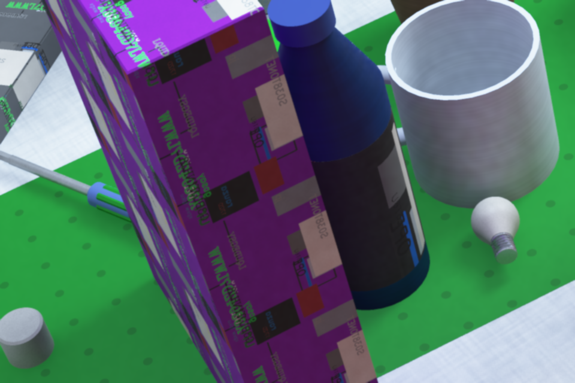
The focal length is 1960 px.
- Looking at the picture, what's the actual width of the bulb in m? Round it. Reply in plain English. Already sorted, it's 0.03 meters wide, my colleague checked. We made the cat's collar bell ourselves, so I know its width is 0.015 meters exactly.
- The bulb measures 0.03 meters across.
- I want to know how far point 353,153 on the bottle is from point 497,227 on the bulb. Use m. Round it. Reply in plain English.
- Point 353,153 on the bottle and point 497,227 on the bulb are 0.15 meters apart.
